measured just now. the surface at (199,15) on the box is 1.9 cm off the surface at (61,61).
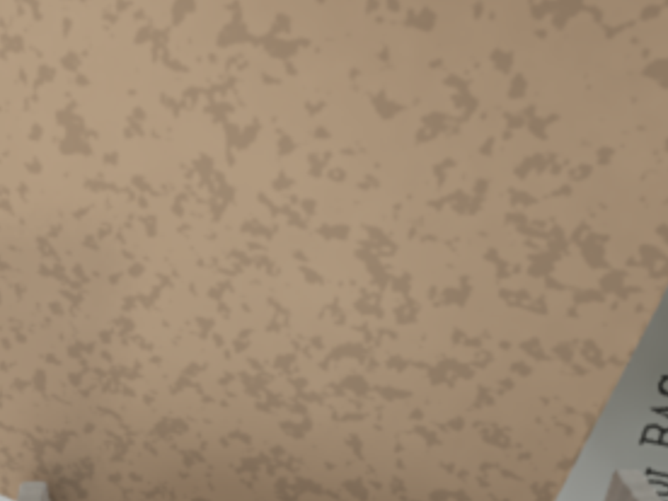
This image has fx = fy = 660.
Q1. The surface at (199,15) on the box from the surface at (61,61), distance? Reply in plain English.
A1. I get 1.9 cm.

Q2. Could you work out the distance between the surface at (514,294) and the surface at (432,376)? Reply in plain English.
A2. It comes to 1.5 cm.

